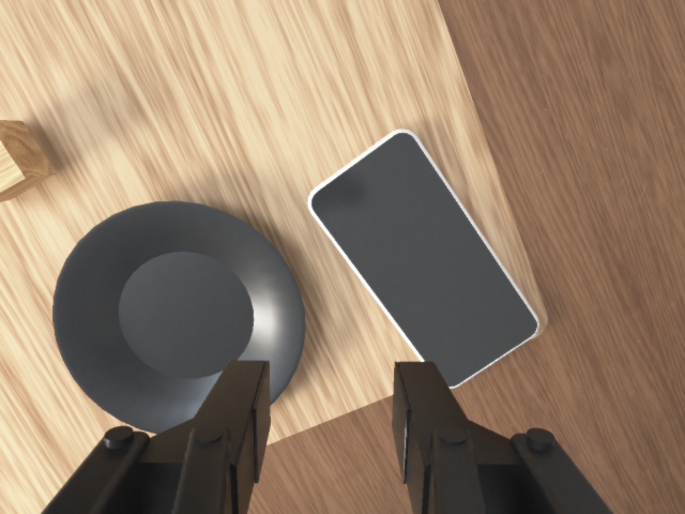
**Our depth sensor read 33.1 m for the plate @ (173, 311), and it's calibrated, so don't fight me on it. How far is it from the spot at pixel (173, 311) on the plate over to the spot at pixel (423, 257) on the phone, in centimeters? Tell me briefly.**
approx 15.9cm

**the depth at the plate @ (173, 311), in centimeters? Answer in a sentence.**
That 33.1 m doesn't fit this picture. I'd estimate 33.1cm.

